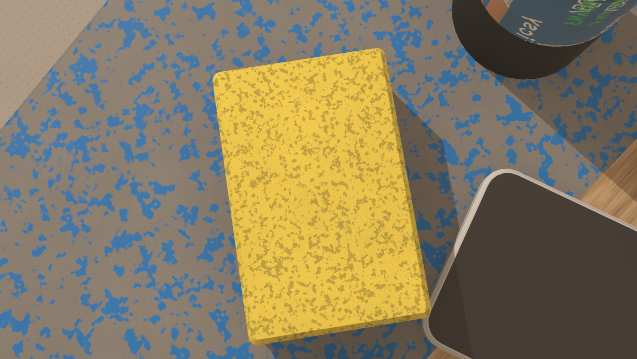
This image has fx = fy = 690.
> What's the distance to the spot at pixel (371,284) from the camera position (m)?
0.245
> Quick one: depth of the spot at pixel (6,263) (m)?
0.279
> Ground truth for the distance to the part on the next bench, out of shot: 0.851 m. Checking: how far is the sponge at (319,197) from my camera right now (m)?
0.25
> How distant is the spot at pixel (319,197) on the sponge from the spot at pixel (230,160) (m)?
0.035
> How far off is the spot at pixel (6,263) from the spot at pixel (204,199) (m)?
0.083
